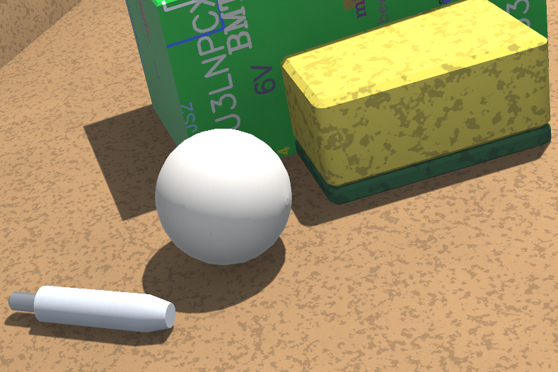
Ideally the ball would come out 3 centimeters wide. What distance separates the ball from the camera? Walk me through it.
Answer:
True span ~ 3.8 cm
Endpoints: (156, 206), (290, 187)
Apparent span = sqrt((290 - 156)**2 + (206 - 187)**2) = 135 px
Focal length ~ 940 px
Distance = focal length * true span / apparent span = 940 * 3.8 / 135 = 26.5 cm
